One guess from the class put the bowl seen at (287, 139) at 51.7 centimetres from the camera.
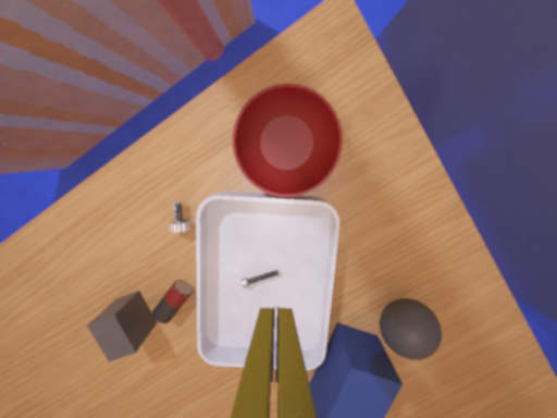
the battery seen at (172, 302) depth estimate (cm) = 32.7
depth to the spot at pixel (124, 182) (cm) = 32.2
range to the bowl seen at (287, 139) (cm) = 30.6
